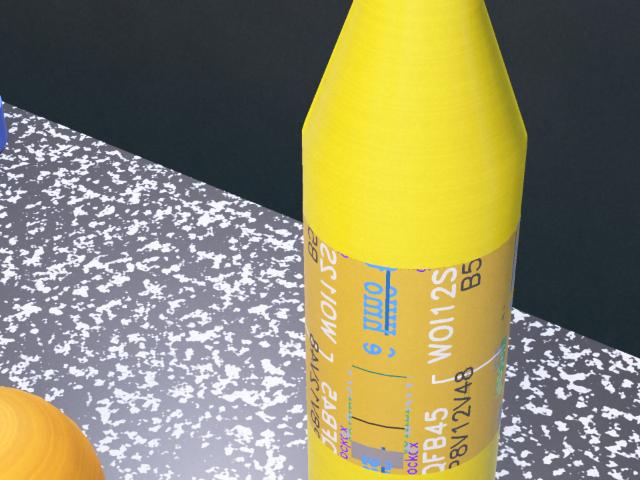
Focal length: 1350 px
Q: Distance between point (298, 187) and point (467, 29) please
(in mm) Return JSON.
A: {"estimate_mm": 689}
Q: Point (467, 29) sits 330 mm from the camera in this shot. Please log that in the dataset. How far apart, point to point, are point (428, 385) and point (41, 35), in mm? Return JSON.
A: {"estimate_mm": 806}
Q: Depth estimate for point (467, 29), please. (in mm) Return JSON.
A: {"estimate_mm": 330}
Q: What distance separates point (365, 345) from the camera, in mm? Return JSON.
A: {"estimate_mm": 370}
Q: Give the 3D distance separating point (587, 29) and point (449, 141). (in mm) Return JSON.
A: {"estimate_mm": 494}
